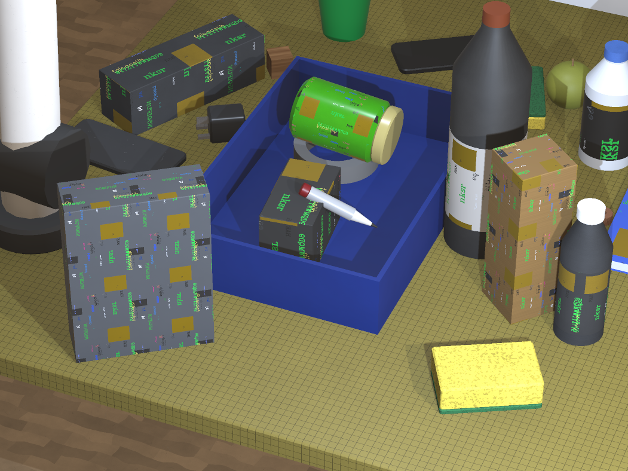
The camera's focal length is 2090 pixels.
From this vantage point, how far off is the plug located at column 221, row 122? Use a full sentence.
The depth of the plug located at column 221, row 122 is 2.57 m.
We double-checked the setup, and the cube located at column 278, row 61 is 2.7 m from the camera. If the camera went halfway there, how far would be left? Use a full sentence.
It works out to 1.35 m.
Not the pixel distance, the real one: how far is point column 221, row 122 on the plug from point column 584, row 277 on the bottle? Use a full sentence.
Measured in 3D, the distance from point column 221, row 122 on the plug to point column 584, row 277 on the bottle is 0.56 m.
